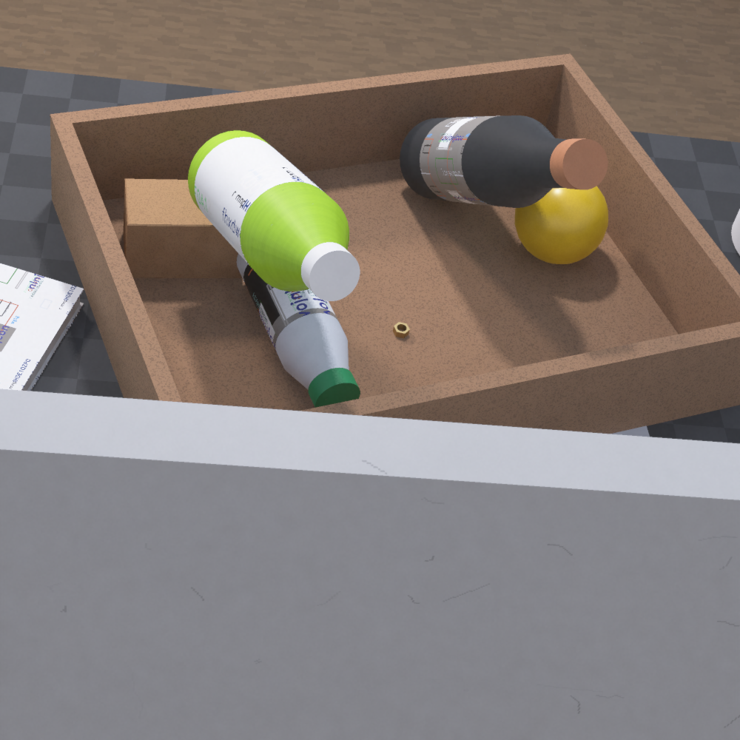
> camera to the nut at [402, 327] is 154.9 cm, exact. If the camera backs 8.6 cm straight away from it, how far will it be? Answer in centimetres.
163.5 cm.
